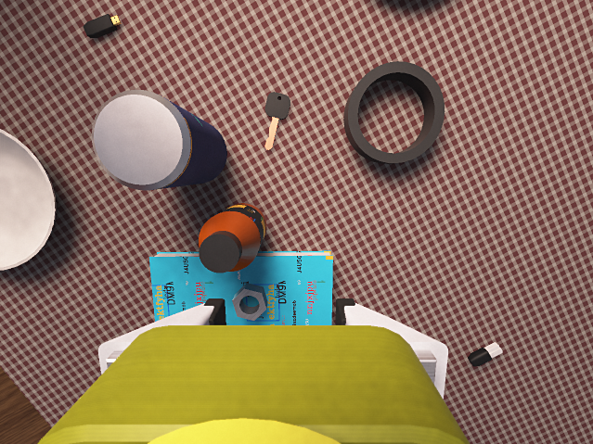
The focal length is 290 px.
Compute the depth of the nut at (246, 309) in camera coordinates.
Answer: Roughly 316 mm
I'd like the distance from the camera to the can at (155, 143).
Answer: Roughly 194 mm
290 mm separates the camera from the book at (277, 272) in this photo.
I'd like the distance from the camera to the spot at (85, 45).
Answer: Roughly 269 mm
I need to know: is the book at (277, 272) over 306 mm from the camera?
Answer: No
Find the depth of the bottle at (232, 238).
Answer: Roughly 199 mm
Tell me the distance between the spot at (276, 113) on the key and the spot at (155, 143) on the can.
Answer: Roughly 133 mm
